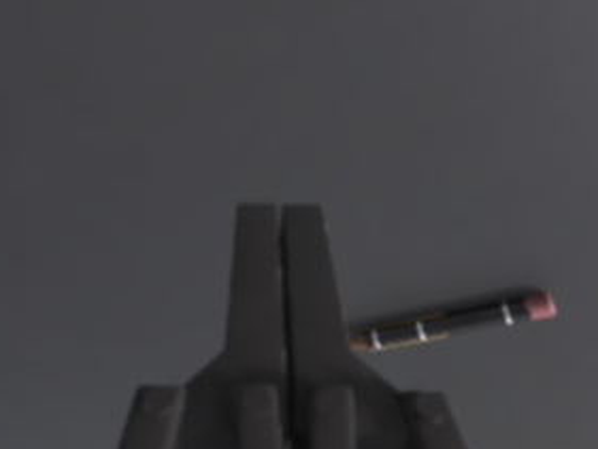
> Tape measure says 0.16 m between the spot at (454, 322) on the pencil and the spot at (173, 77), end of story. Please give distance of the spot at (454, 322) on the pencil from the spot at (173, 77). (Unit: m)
0.16 m
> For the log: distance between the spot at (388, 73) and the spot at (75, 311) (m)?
0.18 m
